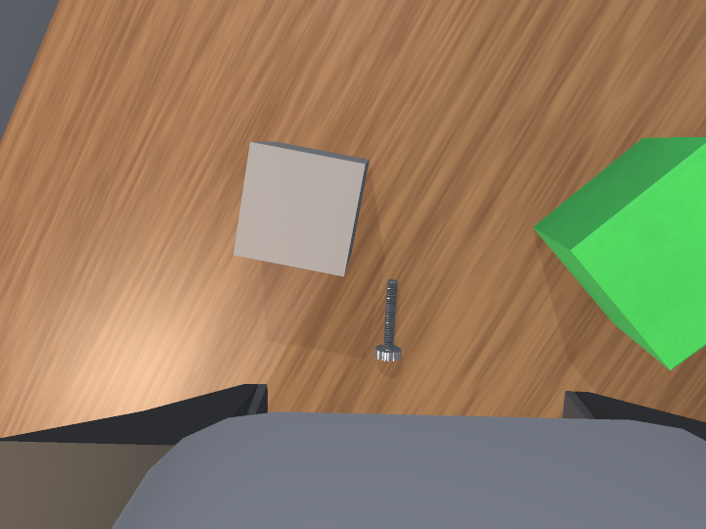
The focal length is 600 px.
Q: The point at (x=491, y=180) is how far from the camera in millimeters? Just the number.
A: 263
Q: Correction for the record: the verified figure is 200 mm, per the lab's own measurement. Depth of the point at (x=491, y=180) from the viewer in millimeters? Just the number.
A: 200
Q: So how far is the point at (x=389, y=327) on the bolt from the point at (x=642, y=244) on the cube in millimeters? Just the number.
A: 84
